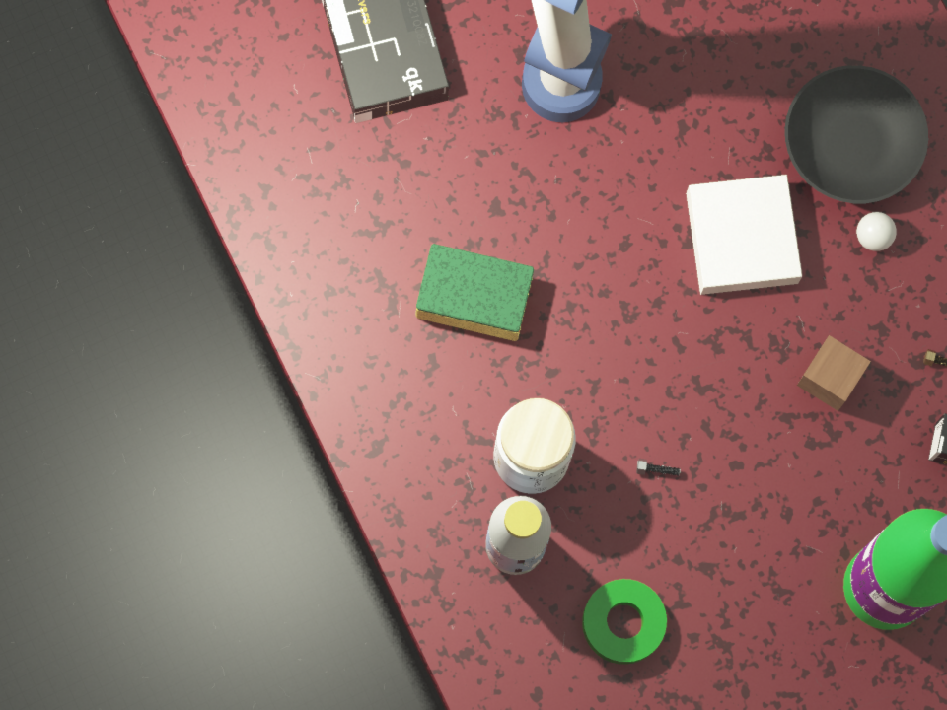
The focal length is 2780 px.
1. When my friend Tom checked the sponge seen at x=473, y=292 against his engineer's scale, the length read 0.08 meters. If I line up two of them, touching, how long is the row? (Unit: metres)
0.16
